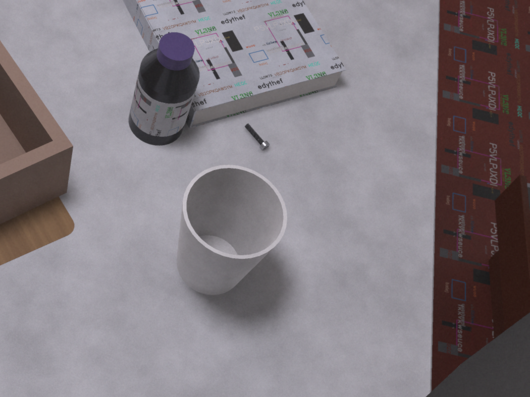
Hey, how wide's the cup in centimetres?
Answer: Approximately 10.8 centimetres.
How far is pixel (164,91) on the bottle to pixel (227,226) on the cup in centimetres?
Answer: Approximately 12.7 centimetres.
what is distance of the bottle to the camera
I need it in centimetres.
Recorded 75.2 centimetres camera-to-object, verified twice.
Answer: 75.2 centimetres.
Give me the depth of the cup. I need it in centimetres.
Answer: Approximately 76.4 centimetres.
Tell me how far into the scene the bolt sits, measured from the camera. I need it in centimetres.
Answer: Approximately 83.7 centimetres.
